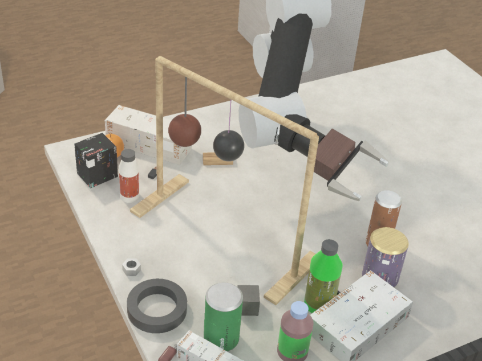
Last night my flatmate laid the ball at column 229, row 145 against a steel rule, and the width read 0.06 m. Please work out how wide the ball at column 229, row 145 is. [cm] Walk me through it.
Actual span = 6.0 cm (your figure)
Answer: 6.0 cm
